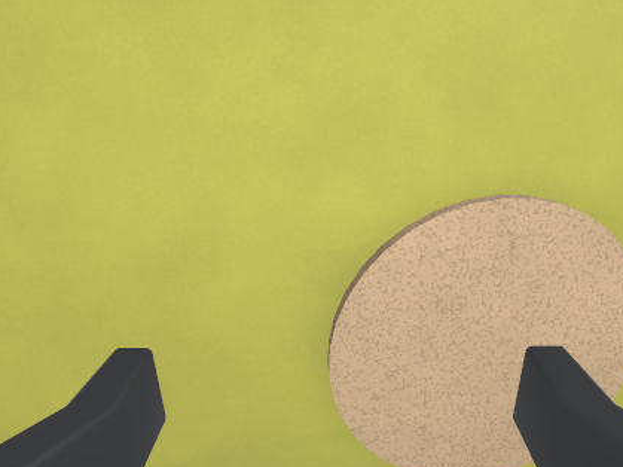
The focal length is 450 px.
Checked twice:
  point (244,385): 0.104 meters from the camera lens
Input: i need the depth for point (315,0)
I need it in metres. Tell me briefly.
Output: 0.078 meters.
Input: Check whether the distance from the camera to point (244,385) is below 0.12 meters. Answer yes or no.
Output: yes
